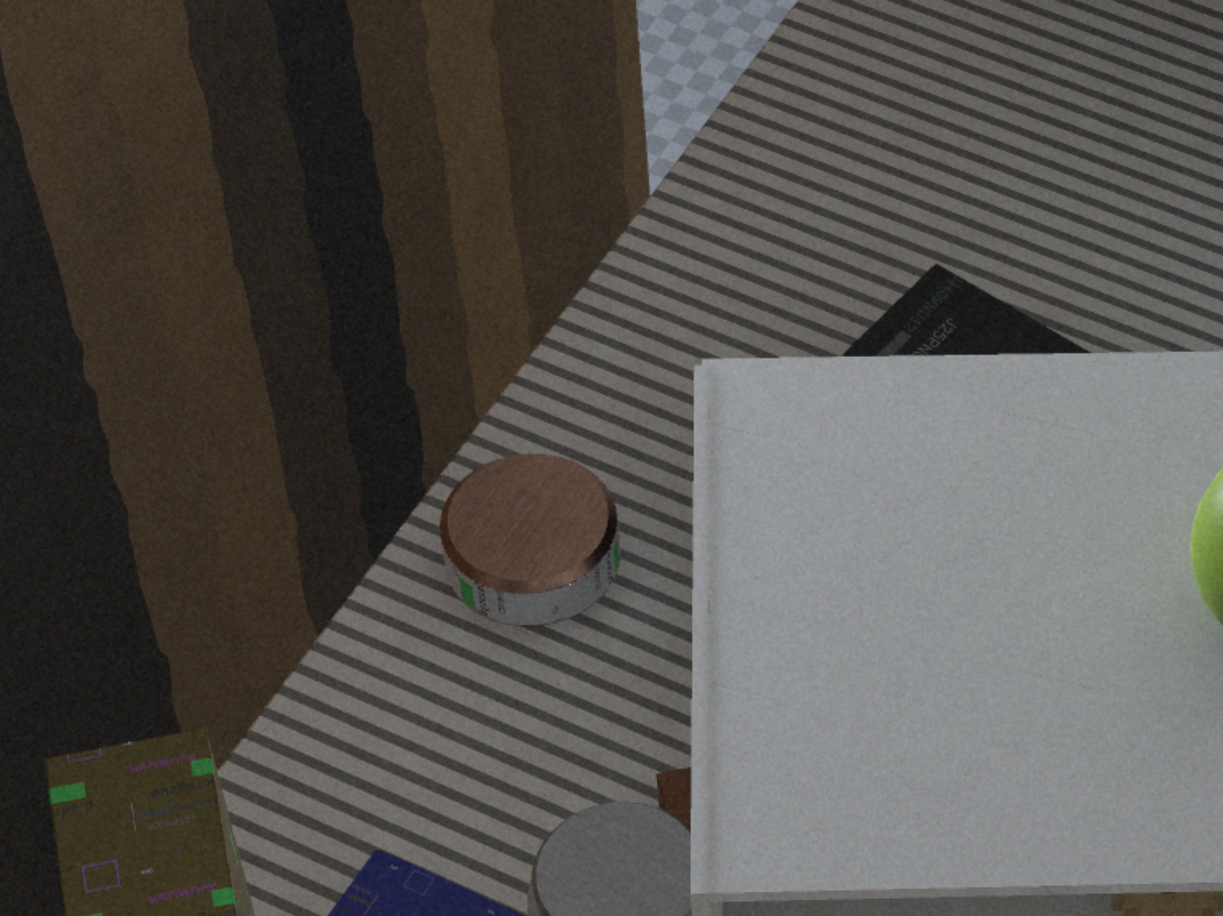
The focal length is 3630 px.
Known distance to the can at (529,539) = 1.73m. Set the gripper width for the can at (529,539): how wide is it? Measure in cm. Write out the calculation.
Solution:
Depth: about 173.0 cm (from the question)
Edge pixels: (444, 550), (618, 528)
Size in the image = sqrt((618 - 444)^2 + (550 - 528)^2) = 175 px
True size = depth * size in the image / focal length = 173.0 * 175 / 3630 = 8.3 cm
